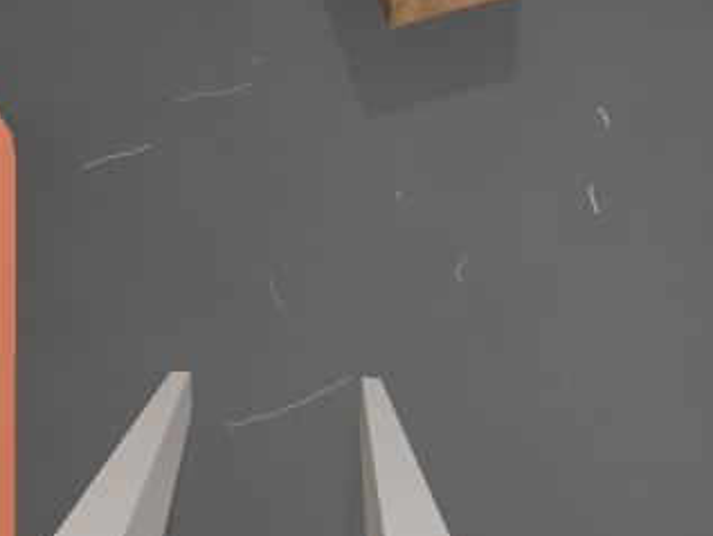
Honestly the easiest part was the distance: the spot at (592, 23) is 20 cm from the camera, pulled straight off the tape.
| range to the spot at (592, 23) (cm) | 20 |
